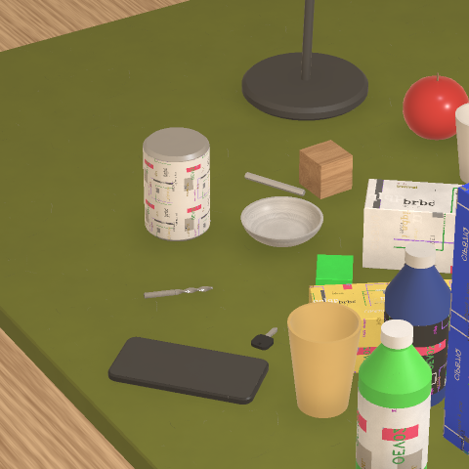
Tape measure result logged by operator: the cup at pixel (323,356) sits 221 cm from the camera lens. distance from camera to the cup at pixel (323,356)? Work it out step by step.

Depth ≈ 221.0 cm (as stated)
Answer: 221.0 cm
